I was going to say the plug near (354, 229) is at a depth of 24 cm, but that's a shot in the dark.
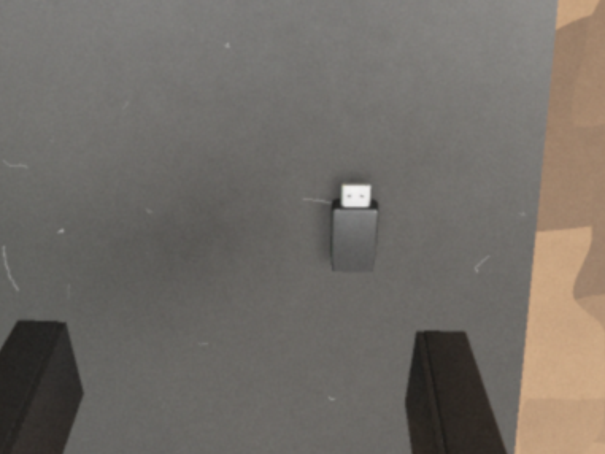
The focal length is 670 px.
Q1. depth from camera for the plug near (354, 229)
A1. 19.8 cm

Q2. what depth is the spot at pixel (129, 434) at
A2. 26.5 cm

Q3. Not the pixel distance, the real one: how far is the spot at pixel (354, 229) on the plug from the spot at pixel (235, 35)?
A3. 6.5 cm

